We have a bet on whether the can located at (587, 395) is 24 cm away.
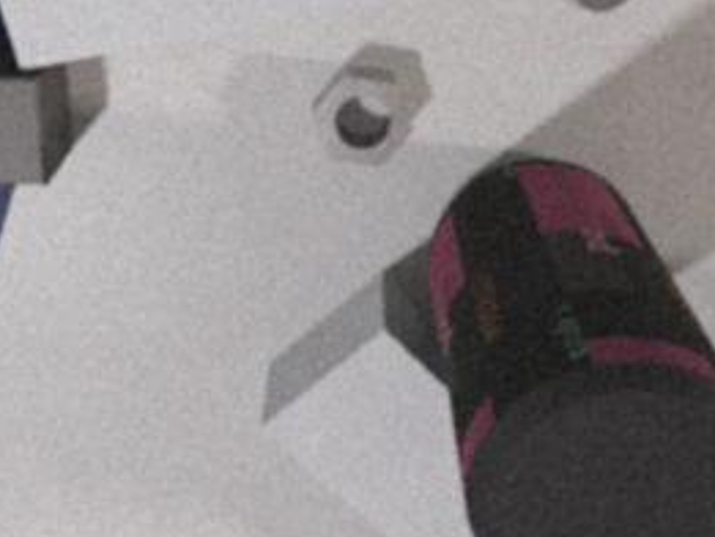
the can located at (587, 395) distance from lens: 21.1 cm
